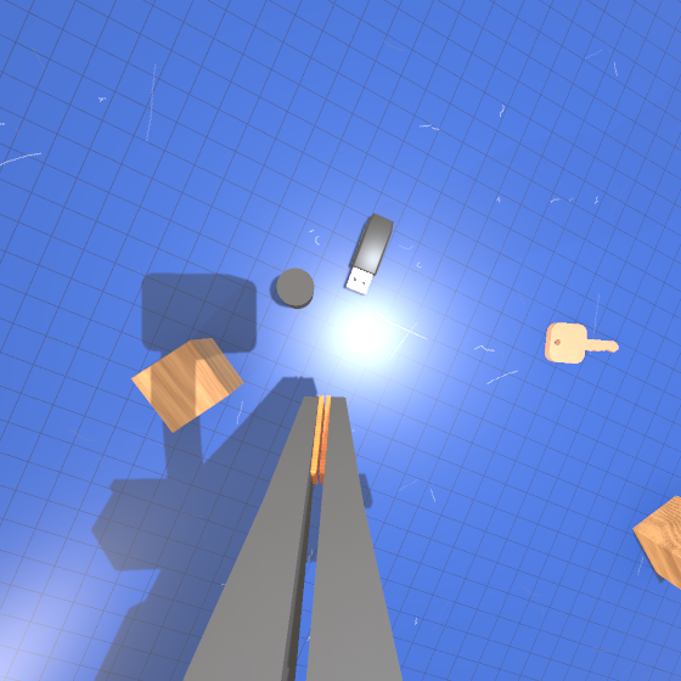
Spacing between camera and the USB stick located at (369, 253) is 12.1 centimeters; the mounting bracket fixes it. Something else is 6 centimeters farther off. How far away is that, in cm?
18.1 centimeters
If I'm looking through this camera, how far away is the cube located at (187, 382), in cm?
9.8 centimeters
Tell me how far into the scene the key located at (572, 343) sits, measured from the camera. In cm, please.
13.7 centimeters
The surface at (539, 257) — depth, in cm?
13.6 centimeters
